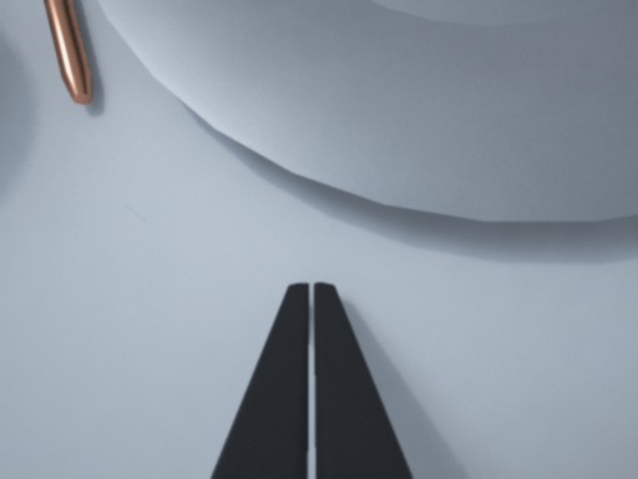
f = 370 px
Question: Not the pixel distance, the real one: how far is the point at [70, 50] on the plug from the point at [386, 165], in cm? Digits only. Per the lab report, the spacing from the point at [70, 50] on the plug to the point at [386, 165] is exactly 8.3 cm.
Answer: 8.3

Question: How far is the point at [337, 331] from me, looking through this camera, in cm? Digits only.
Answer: 6.4

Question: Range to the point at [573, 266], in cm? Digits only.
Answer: 8

